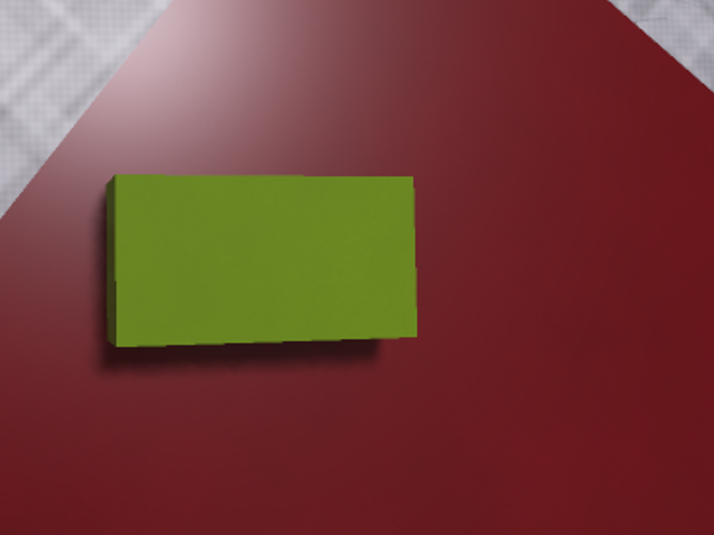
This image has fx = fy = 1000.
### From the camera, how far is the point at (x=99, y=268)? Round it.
21cm

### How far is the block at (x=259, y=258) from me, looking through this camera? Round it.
20cm

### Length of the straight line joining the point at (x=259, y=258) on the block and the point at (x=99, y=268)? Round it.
4cm

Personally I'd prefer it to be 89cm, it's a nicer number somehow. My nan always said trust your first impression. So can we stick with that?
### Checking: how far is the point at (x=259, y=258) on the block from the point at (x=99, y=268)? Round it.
4cm

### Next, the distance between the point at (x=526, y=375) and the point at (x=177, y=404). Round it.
8cm

